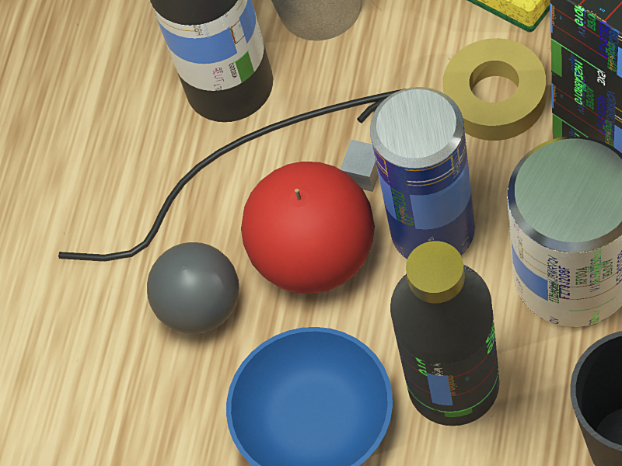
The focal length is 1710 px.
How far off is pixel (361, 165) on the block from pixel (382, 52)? Around 10 centimeters, point to point.
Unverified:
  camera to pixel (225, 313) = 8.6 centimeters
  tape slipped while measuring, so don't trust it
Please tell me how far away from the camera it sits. Around 104.1 centimeters.
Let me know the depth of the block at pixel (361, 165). Looks like 108.7 centimeters.
